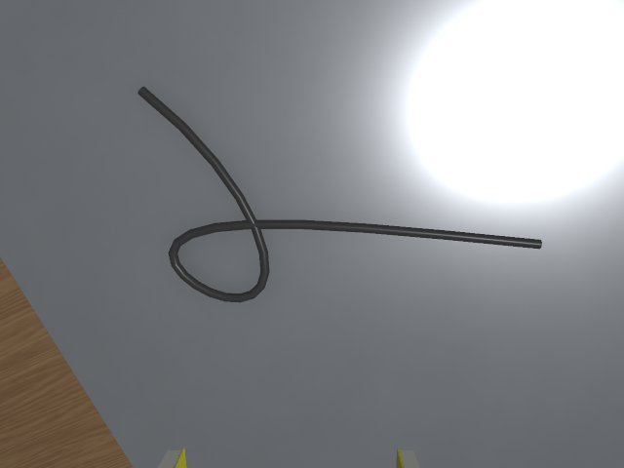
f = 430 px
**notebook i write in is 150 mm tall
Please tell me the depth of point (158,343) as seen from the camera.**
338 mm

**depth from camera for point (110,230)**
319 mm

